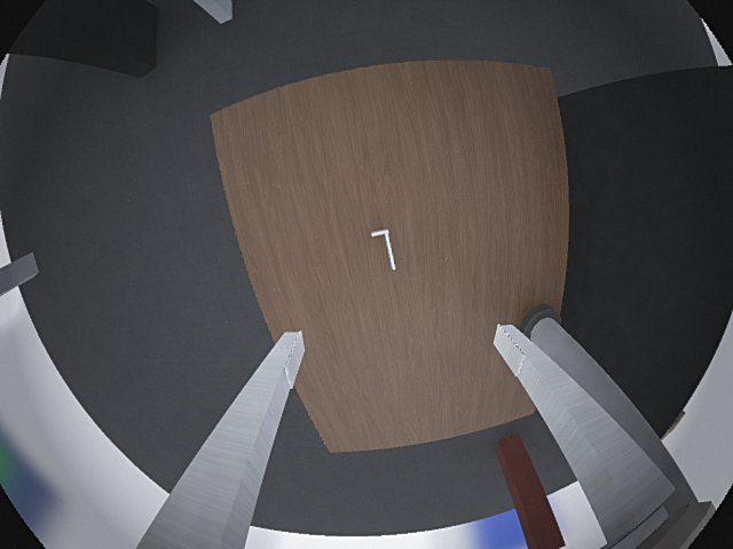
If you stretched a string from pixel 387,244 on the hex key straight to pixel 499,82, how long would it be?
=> Straight-line distance, pixel 387,244 on the hex key to pixel 499,82: 29.5 cm.
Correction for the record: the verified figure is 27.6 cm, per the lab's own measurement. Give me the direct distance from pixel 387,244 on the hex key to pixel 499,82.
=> Straight-line distance, pixel 387,244 on the hex key to pixel 499,82: 27.6 cm.
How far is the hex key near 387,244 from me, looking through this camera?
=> The range from the camera to the hex key near 387,244 is 33.1 cm.
